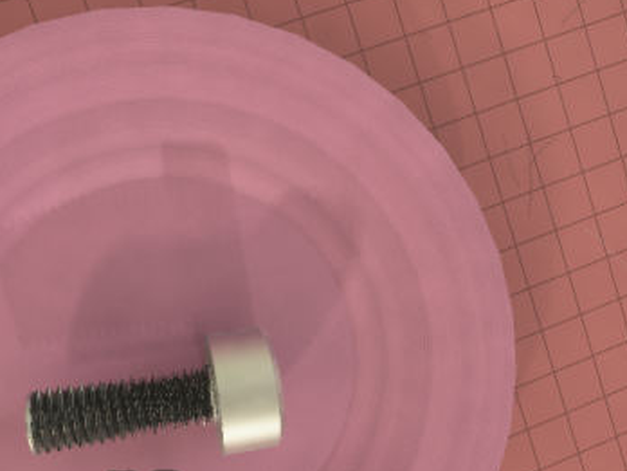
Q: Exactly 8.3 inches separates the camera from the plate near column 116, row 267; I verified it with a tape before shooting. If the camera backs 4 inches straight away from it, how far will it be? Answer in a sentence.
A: That comes to 12.3 inches.
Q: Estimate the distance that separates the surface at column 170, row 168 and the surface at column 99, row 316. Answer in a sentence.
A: Taking depth into account, the surface at column 170, row 168 and the surface at column 99, row 316 are 2.1 inches apart.
